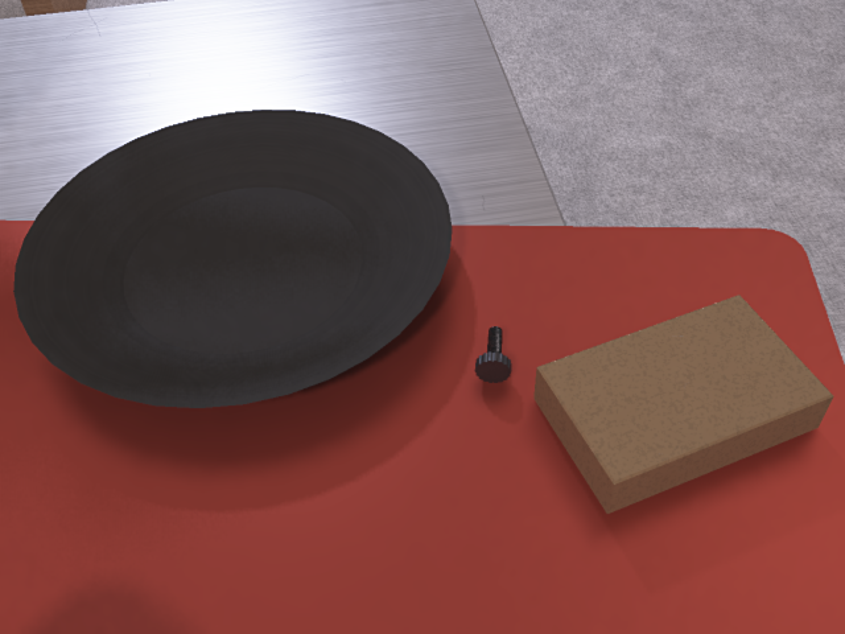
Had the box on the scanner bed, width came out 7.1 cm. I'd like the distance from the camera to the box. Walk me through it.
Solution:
Real size ≈ 7.1 cm (your figure)
Edges: (654, 325), (713, 469)
Size in the image = √((713 - 654)² + (469 - 325)²) = 156 px
Focal length ≈ 890 px
Distance = focal length × real size / size in the image = 890 × 7.1 / 156 = 40.5 cm
